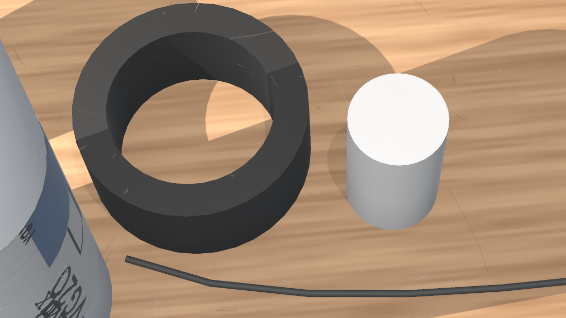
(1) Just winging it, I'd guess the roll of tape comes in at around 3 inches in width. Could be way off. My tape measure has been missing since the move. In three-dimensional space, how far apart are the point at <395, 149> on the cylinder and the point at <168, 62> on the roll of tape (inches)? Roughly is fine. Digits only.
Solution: 5
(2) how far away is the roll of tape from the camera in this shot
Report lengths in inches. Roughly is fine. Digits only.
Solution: 26
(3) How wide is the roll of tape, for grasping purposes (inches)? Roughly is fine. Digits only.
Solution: 4
